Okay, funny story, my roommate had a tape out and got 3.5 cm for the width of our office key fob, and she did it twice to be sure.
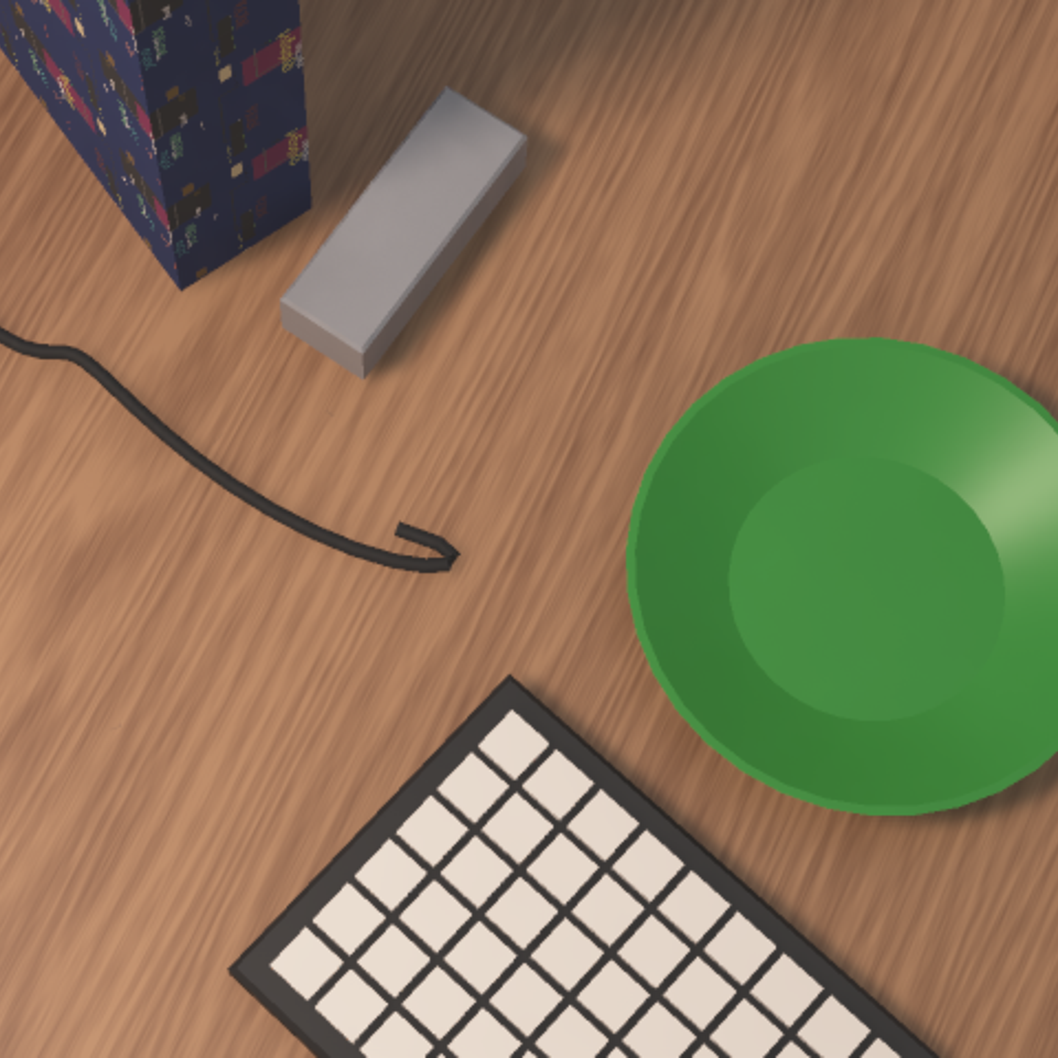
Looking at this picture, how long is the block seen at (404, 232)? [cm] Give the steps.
Depth ~ 91.5 cm
Edge pixels: (316, 347), (492, 115)
Size in pixels = sqrt((492 - 316)**2 + (347 - 115)**2) = 291 px
Focal length ~ 2720 px
Real size = depth * size in pixels / focal length = 91.5 * 291 / 2720 = 9.8 cm
